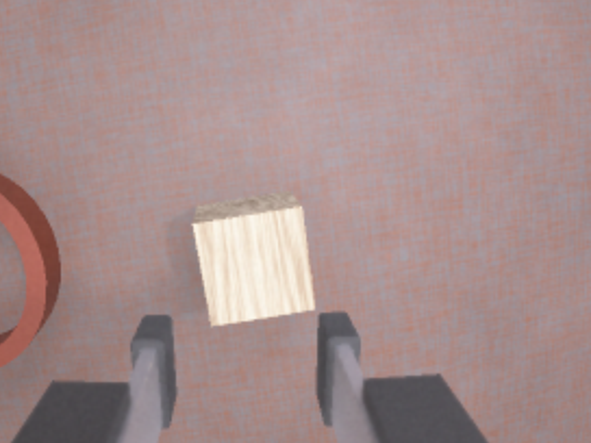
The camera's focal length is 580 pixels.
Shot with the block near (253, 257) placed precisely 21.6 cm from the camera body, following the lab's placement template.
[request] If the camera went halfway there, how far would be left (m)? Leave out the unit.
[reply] 0.108
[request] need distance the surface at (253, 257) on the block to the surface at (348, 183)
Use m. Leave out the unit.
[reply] 0.065
